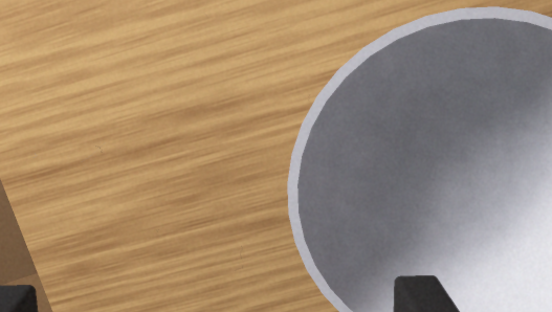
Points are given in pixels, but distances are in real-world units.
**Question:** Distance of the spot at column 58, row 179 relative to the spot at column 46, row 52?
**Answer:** 1.8 inches

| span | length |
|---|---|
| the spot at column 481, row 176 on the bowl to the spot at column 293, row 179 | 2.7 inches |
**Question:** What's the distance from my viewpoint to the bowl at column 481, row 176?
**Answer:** 7.7 inches

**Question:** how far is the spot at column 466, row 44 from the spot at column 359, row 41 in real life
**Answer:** 1.3 inches

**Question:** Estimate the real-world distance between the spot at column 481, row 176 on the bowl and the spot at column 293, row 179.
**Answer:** 2.7 inches

